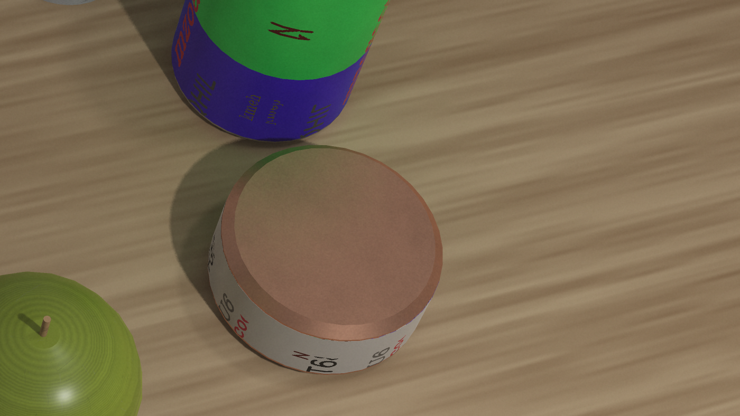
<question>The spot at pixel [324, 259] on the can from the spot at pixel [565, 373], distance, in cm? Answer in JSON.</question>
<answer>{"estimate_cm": 11.1}</answer>
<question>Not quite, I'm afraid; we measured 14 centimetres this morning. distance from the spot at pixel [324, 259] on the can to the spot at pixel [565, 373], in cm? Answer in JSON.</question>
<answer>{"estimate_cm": 14}</answer>
